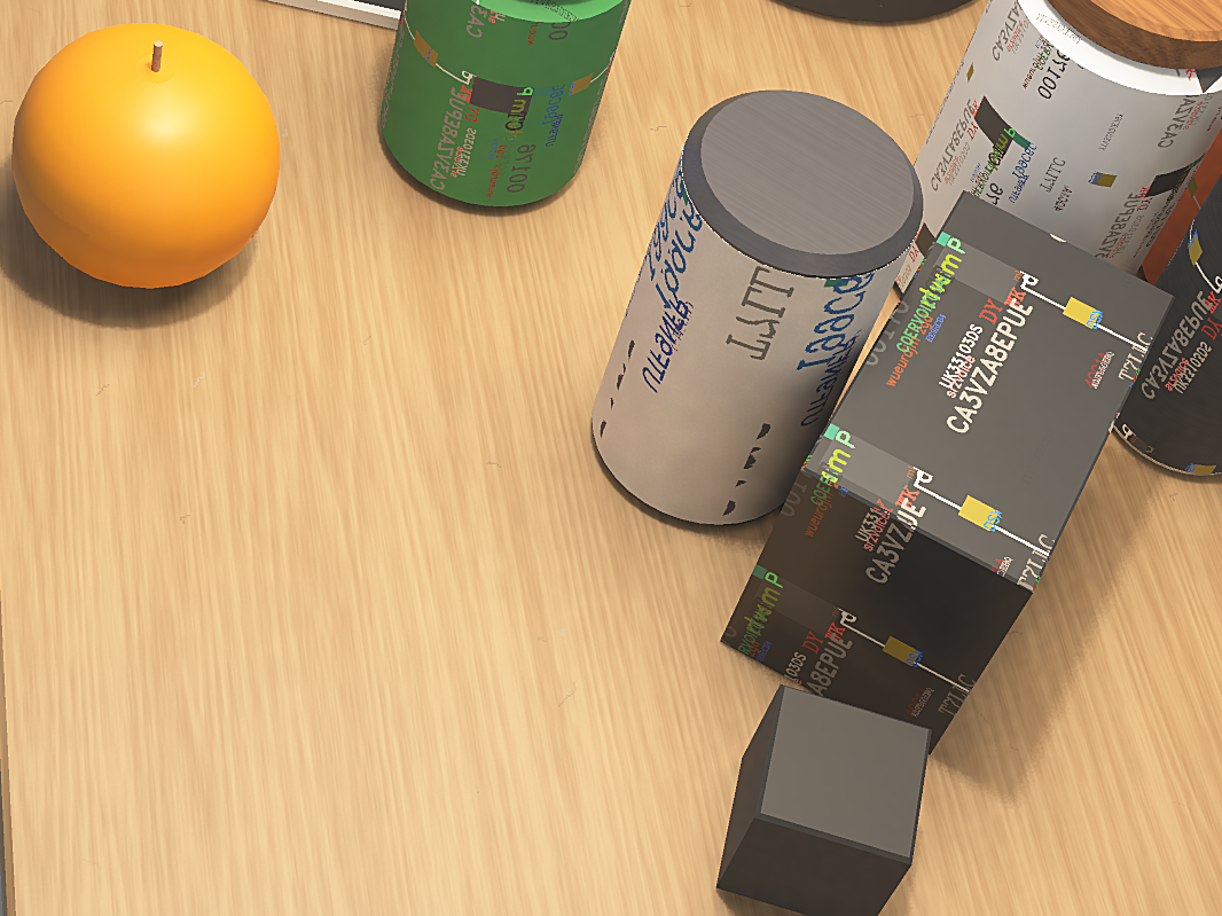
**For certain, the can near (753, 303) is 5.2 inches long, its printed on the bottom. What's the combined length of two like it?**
10.4 inches

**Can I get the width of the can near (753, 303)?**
2.5 inches

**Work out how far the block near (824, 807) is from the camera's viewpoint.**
25.8 inches

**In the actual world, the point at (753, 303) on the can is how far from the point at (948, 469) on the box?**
2.7 inches

